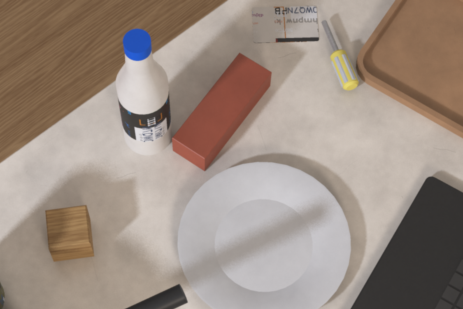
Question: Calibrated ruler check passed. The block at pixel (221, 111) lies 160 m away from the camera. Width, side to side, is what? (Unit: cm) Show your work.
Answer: 160 m can't be right, so I'll go by the picture.
Distance ≈ 135.2 cm
Opposite edges: (204, 97), (240, 125)
Size in pixels = √((240 − 204)² + (125 − 97)²) = 46 px
Focal length ≈ 1090 px
Physical size = distance × size in pixels / focal length = 135.2 × 46 / 1090 = 5.7 cm
